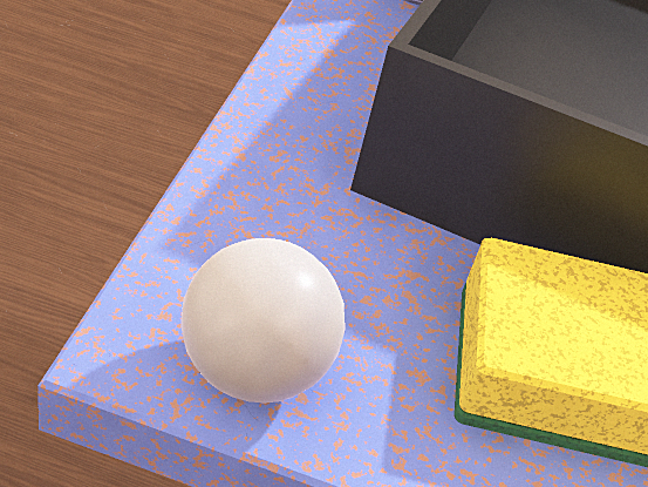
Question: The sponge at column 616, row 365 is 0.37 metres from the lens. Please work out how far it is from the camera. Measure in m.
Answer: Depth: 0.37 metres.

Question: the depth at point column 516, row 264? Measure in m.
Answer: 0.4 metres from the camera.

